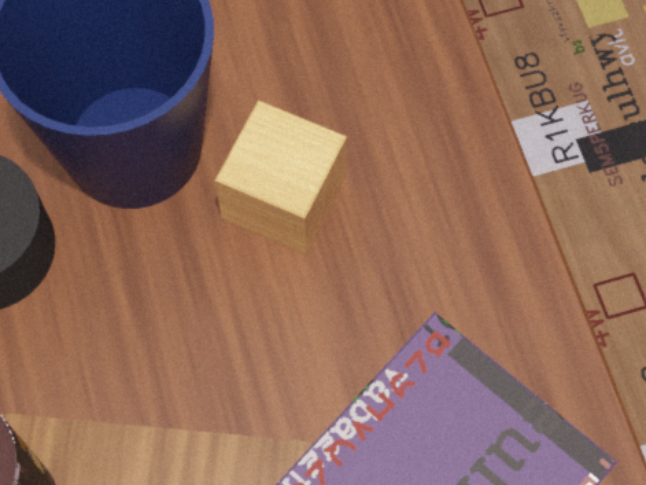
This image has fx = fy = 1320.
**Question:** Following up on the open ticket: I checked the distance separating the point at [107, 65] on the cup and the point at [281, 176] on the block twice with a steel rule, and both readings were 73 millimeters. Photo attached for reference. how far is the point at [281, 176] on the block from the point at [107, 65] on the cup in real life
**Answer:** 73 millimeters.

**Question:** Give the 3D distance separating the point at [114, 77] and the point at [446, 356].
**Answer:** About 162 millimeters.

